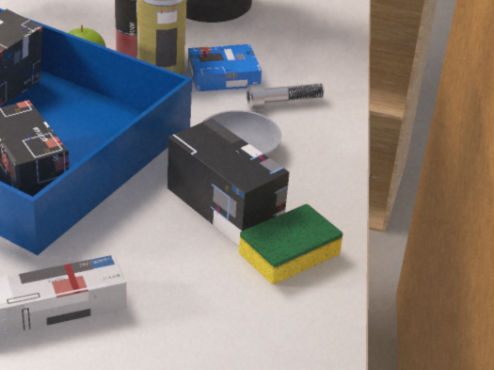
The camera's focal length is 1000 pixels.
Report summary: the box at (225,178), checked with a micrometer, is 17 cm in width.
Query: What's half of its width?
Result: 8.5 cm
